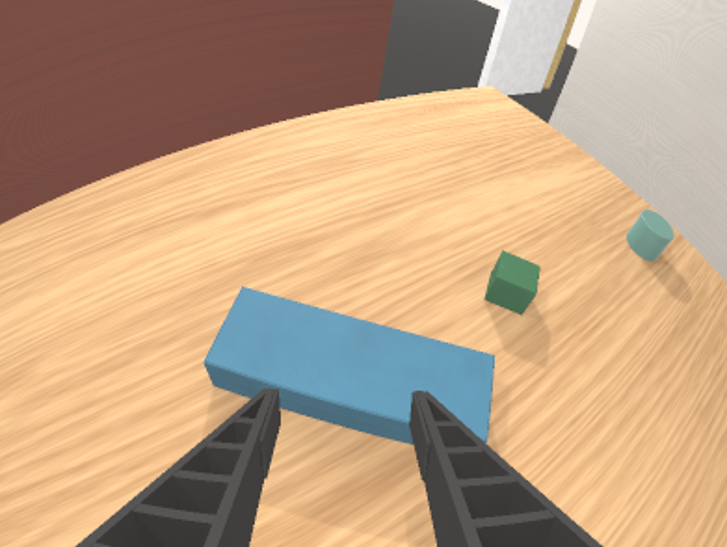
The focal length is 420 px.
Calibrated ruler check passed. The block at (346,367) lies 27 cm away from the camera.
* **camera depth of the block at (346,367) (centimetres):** 27
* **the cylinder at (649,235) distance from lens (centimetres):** 43.3
